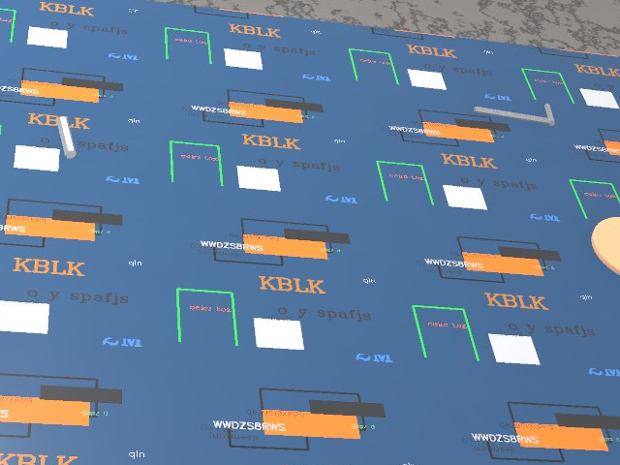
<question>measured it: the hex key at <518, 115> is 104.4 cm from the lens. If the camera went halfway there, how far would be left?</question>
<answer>That would be 52.2 cm.</answer>
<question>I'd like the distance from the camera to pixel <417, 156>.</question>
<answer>The depth of pixel <417, 156> is 97.6 cm.</answer>
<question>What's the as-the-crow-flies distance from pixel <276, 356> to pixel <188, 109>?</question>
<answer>Taking depth into account, pixel <276, 356> and pixel <188, 109> are 25.8 cm apart.</answer>
